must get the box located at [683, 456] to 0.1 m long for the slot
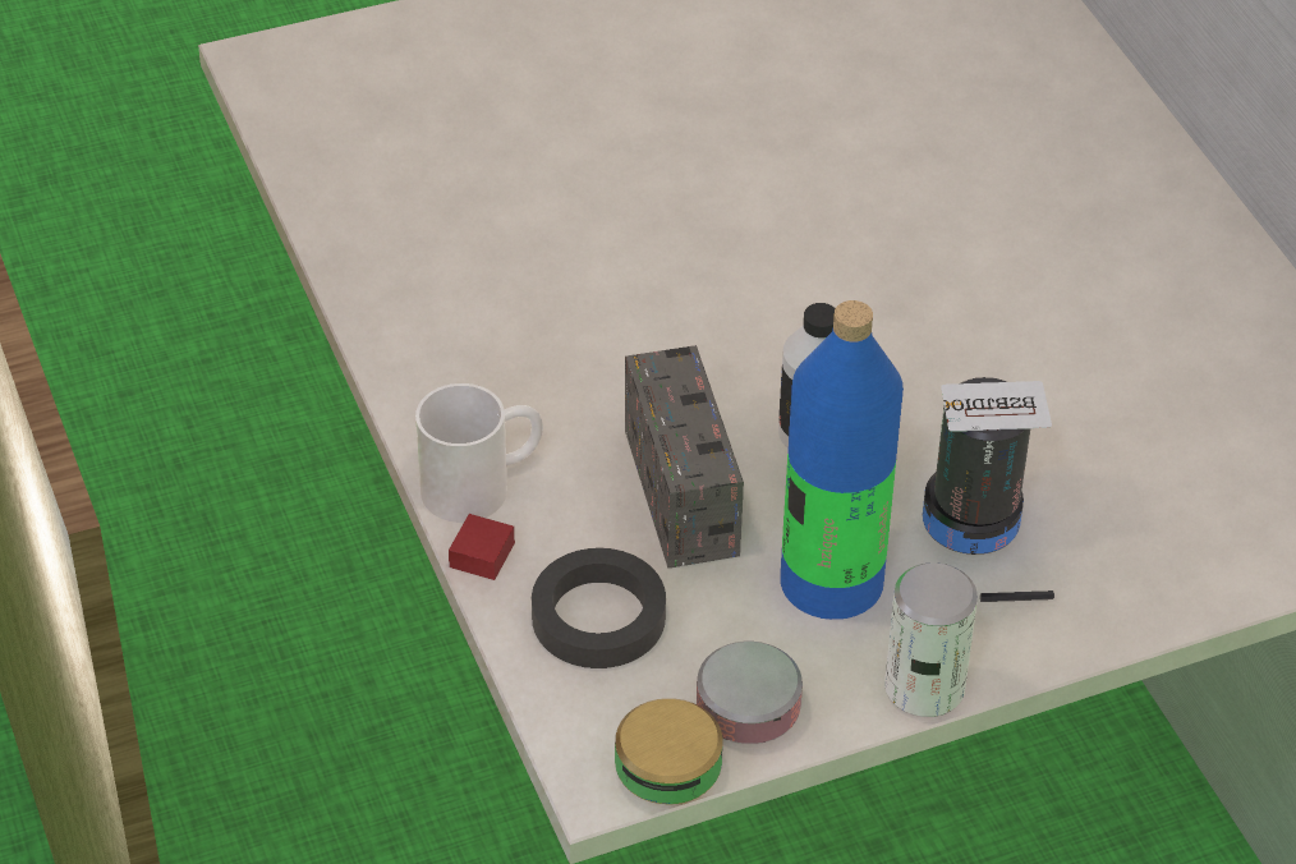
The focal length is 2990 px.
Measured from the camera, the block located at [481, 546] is 2.5 m away.
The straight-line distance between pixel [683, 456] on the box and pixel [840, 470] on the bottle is 0.2 m.
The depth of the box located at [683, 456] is 2.5 m.
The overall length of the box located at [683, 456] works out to 0.2 m.
